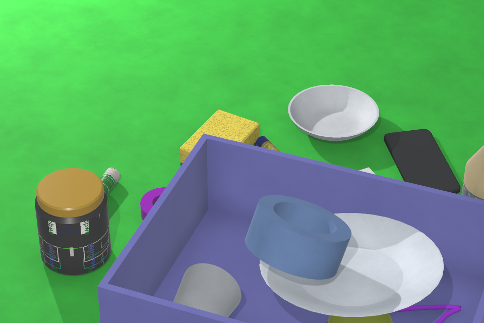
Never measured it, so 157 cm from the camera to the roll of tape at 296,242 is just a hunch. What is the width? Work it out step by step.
Depth ~ 143.6 cm
Opposite edges: (252, 220), (343, 254)
Size in the image = sqrt((343 - 252)**2 + (254 - 220)**2) = 97 px
Focal length ~ 1280 px
Real size = depth * size in the image / focal length = 143.6 * 97 / 1280 = 10.9 cm
